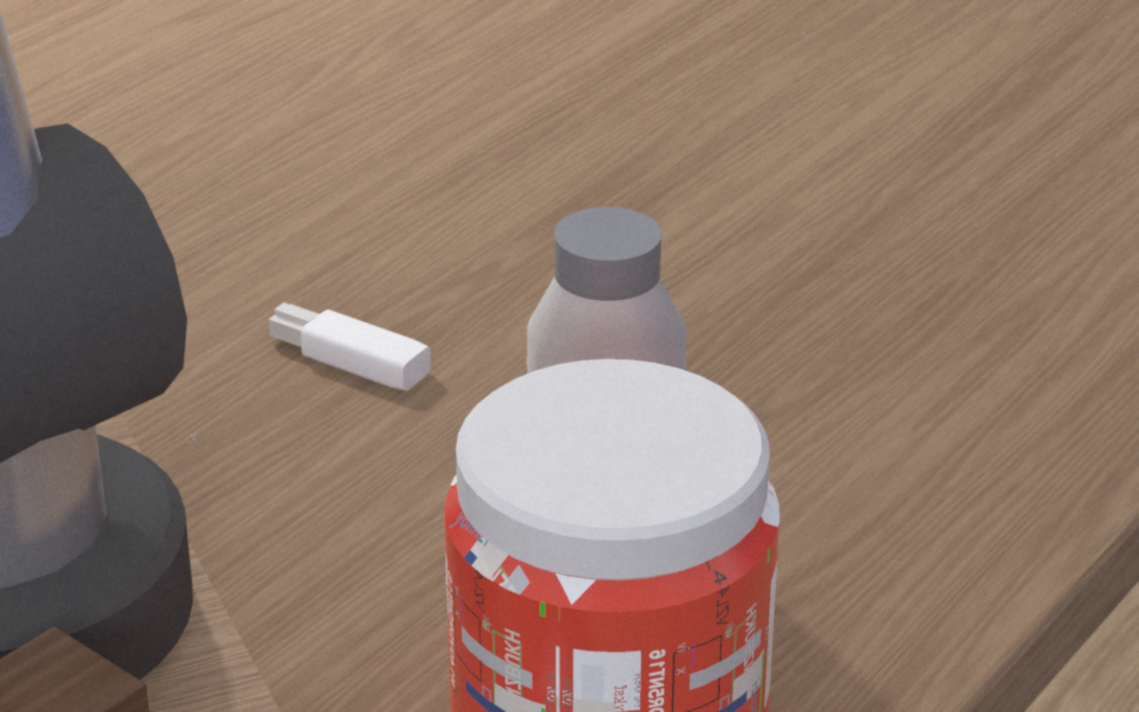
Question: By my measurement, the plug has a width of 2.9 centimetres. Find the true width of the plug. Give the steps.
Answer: Real span ~ 2.9 cm, as given
So the width is 2.9 cm.
